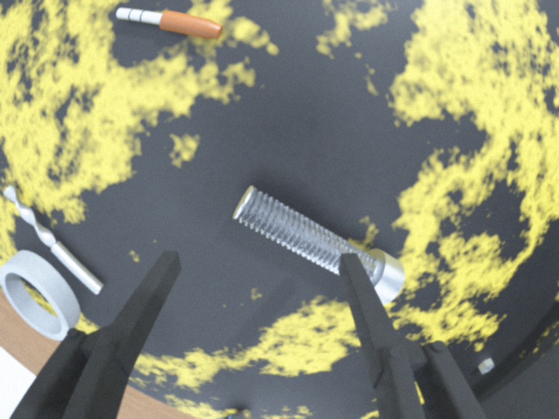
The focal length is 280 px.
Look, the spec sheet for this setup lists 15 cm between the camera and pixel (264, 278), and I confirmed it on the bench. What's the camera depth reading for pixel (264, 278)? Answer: 15 cm
